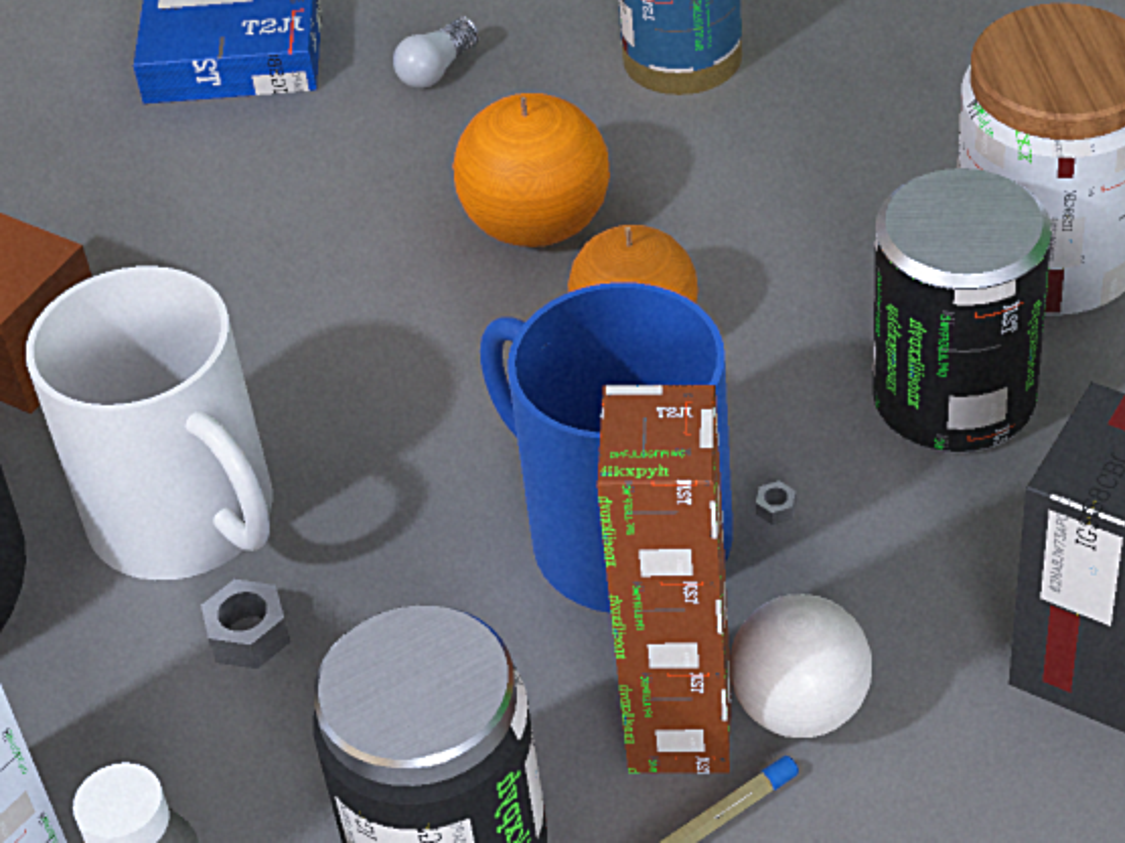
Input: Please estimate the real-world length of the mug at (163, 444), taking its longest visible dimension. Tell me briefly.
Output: Along its longest axis, the mug at (163, 444) measures 13.6 cm.
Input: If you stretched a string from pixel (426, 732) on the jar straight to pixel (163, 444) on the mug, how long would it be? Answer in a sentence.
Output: The vector from pixel (426, 732) on the jar to pixel (163, 444) on the mug has a length of 20.9 cm.
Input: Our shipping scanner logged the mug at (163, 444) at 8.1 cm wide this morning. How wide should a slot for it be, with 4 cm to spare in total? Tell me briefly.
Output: That would be 12.1 cm.
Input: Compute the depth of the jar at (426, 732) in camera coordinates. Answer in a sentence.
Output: The distance from the camera to the jar at (426, 732) is 84 cm.
